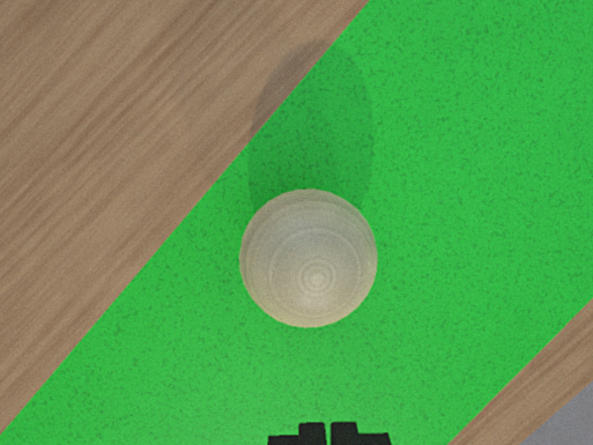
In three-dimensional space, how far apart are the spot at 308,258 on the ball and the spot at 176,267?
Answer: around 96 millimetres
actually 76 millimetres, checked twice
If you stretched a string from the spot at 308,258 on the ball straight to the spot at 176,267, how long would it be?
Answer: 76 millimetres
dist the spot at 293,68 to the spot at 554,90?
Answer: around 116 millimetres
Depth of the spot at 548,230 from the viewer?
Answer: around 201 millimetres
